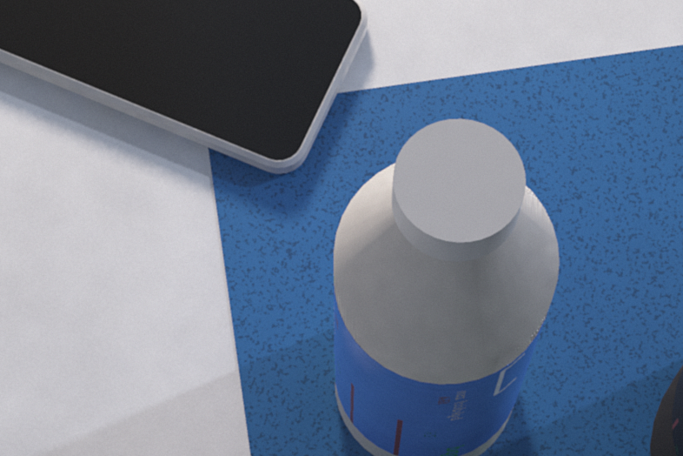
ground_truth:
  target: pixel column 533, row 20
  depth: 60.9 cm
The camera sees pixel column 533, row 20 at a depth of 60.9 cm.
